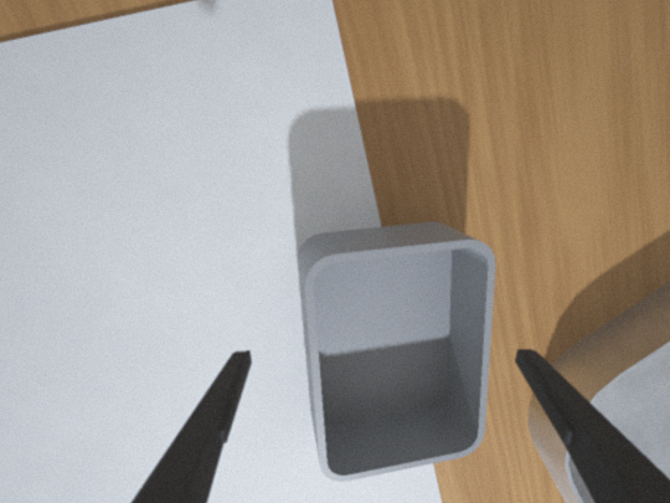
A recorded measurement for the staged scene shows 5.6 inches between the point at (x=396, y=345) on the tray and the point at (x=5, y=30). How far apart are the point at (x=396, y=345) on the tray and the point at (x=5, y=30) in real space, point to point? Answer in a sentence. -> The Euclidean distance from the point at (x=396, y=345) on the tray to the point at (x=5, y=30) measures 5.6 inches.
